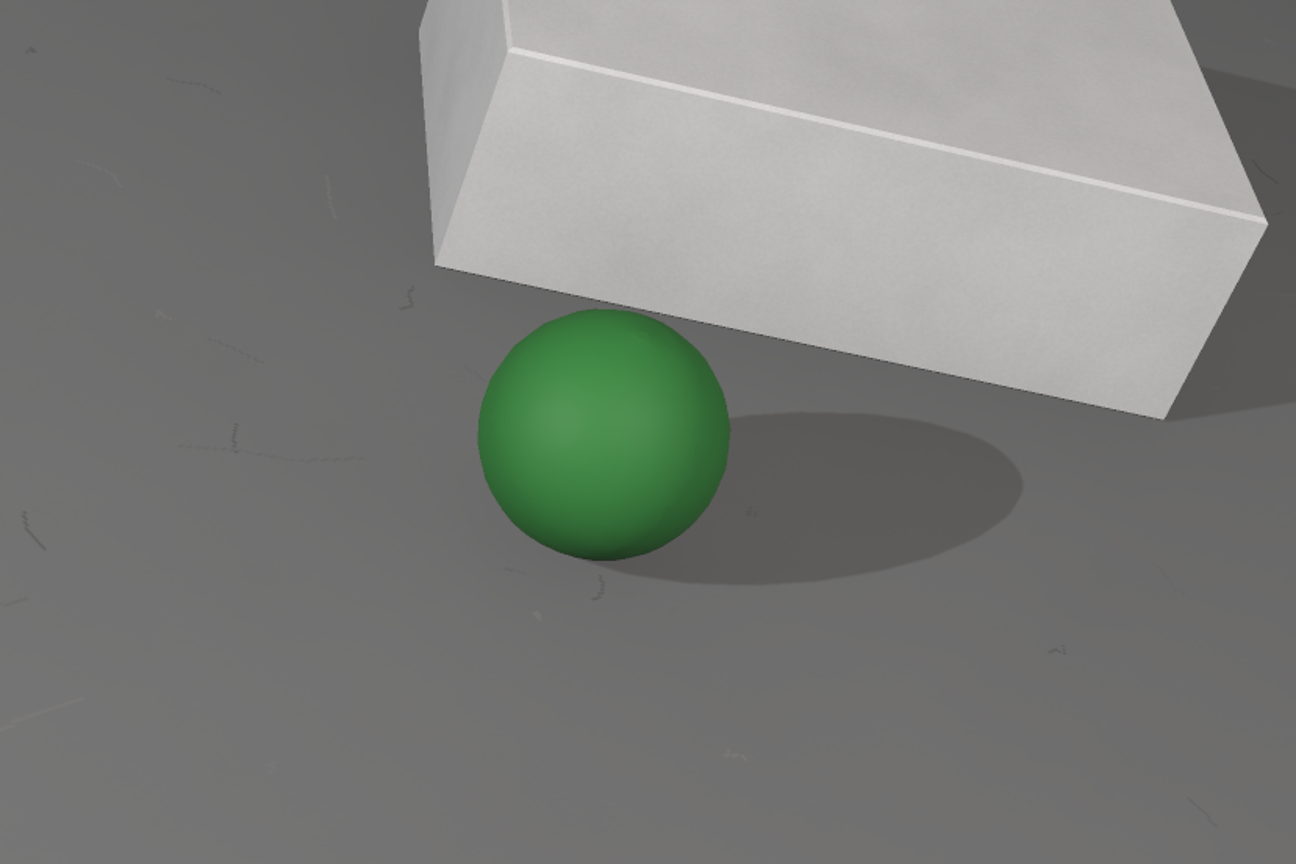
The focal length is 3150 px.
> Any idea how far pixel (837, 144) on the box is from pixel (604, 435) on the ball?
10.3 cm
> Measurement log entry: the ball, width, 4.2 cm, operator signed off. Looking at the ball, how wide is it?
4.2 cm
